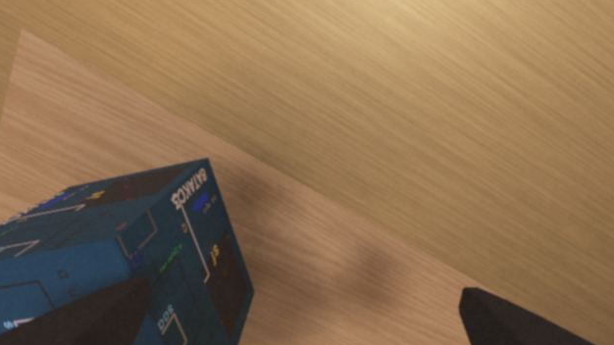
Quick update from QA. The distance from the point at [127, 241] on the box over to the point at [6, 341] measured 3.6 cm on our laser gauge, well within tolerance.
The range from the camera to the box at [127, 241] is 8.8 cm.
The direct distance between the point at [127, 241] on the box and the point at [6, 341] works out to 3.6 cm.
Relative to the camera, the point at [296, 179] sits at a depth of 15 cm.
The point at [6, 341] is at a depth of 5.3 cm.
